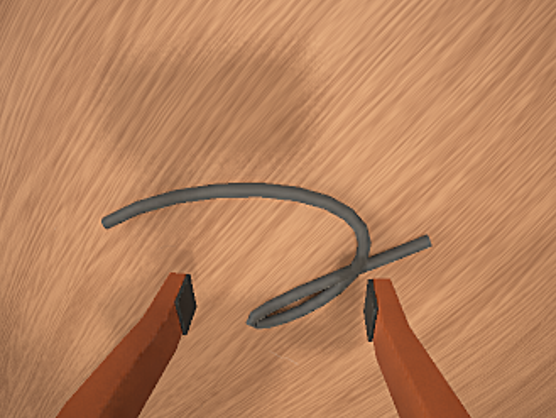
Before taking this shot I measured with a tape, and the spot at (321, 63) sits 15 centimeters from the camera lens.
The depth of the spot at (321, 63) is 15 centimeters.
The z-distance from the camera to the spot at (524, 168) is 16 centimeters.
